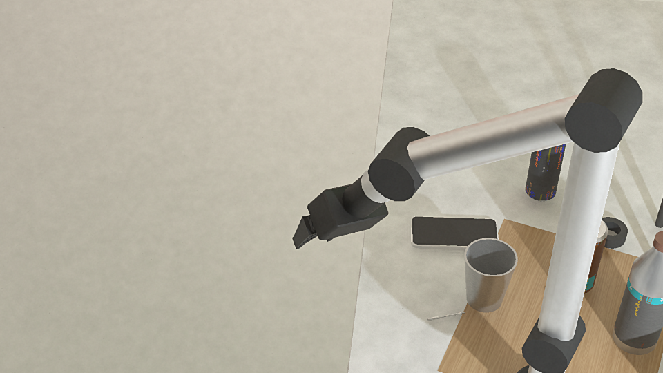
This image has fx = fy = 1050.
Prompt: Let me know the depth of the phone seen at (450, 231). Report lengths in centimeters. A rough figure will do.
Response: It's about 172 centimeters away.

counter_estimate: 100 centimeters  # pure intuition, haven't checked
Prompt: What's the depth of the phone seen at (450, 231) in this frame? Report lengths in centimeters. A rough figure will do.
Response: 172 centimeters, roughly.

